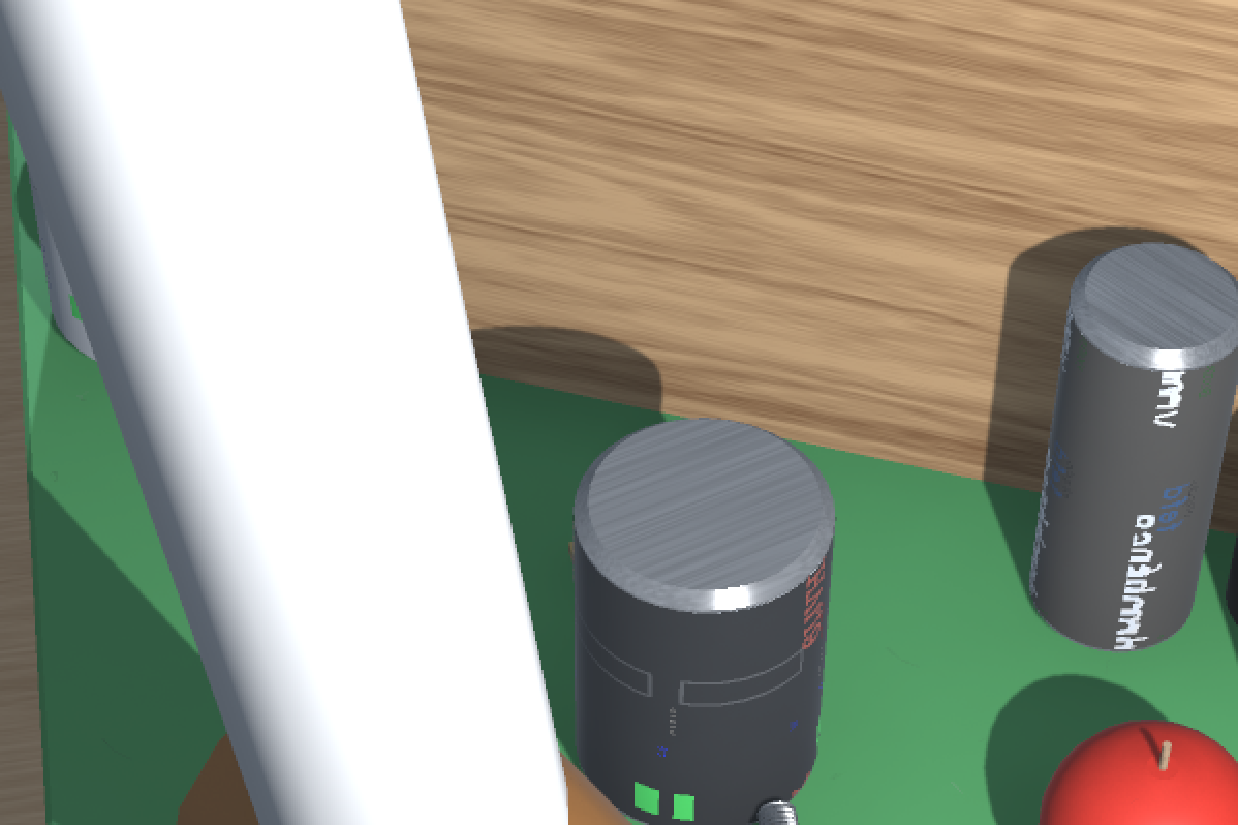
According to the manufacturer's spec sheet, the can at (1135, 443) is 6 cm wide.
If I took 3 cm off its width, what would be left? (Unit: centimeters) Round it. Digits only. 3
